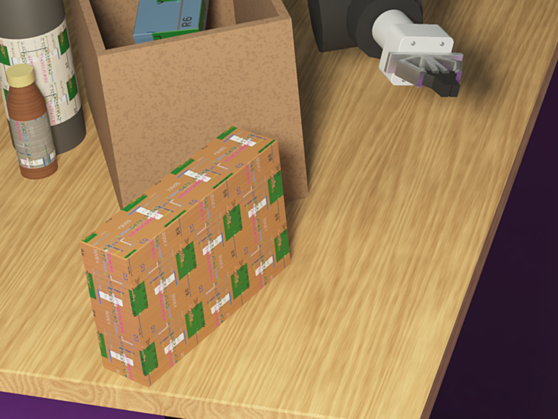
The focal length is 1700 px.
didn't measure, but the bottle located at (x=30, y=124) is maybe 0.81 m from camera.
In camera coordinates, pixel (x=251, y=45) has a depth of 1.73 m.
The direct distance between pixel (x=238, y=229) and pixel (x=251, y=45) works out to 0.2 m.
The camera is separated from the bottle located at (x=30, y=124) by 1.89 m.
